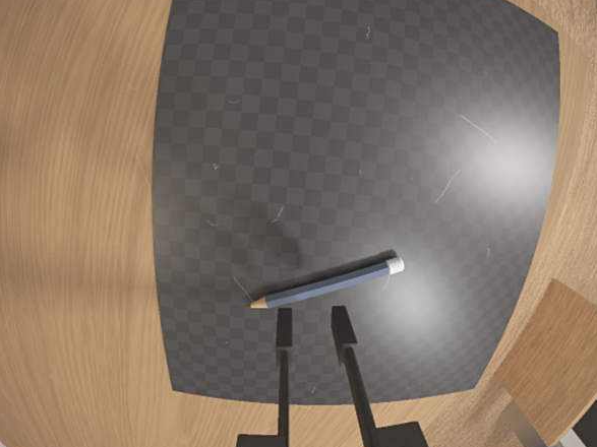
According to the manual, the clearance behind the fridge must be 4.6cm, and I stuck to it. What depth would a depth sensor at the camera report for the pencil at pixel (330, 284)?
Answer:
17.2cm
